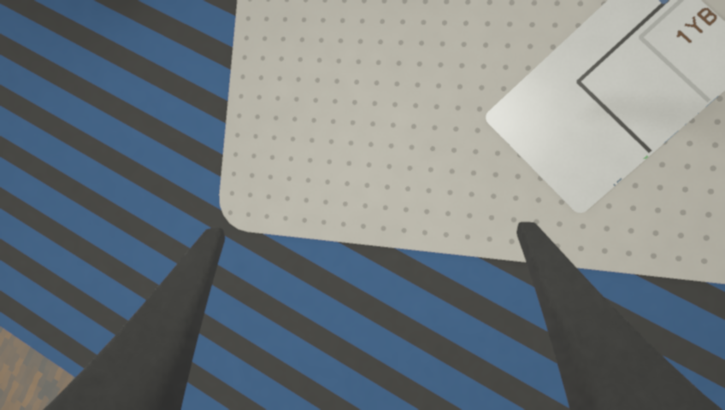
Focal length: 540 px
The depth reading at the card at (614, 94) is 205 mm.
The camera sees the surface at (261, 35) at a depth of 236 mm.
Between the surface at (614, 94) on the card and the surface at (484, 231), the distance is 72 mm.
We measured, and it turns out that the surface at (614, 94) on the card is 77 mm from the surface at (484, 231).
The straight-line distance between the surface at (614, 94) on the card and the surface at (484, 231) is 77 mm.
